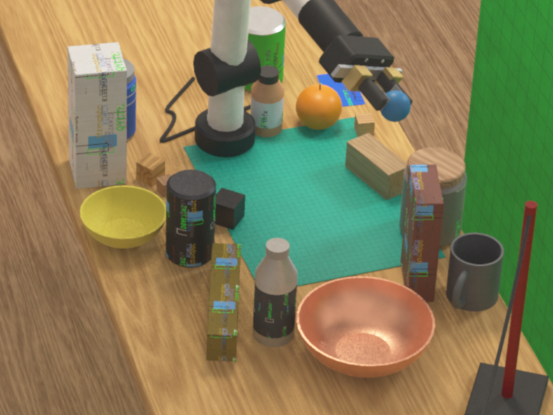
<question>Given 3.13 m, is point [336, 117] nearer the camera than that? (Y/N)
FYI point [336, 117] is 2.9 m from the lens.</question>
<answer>Y</answer>
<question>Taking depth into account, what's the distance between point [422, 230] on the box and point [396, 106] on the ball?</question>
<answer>approx. 0.16 m</answer>
